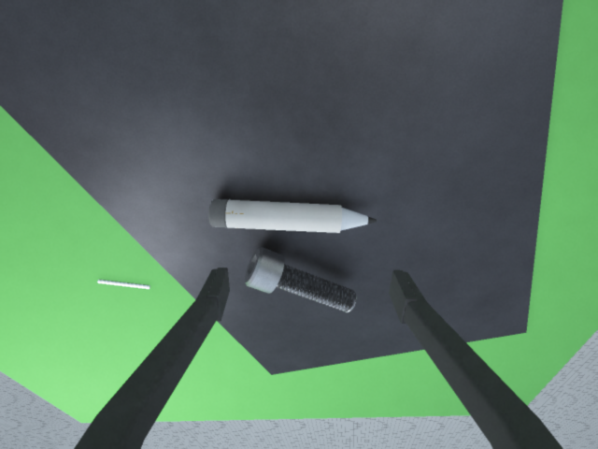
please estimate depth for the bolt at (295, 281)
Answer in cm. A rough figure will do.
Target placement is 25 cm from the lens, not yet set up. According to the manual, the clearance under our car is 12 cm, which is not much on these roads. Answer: 24
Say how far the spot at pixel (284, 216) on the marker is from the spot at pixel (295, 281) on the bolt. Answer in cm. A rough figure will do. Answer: 6
